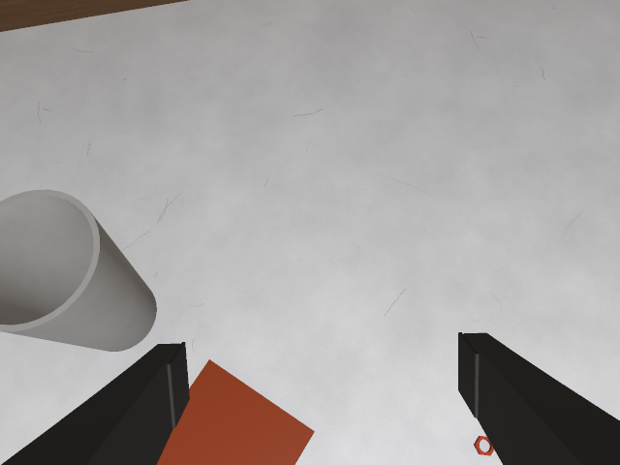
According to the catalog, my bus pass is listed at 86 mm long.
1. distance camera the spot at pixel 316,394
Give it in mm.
313 mm
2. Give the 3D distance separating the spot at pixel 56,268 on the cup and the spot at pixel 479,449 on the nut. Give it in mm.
261 mm
